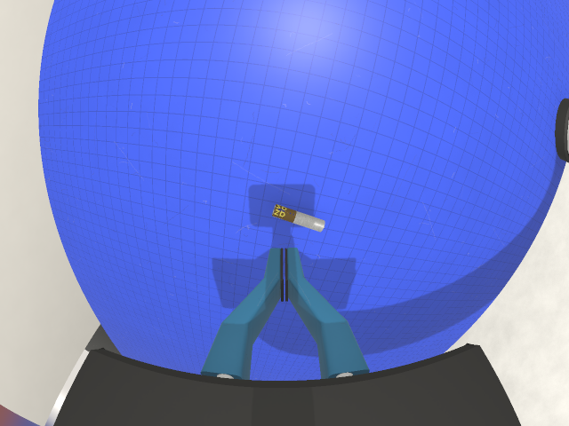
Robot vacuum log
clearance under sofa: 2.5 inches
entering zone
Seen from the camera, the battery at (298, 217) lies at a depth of 7.2 inches.
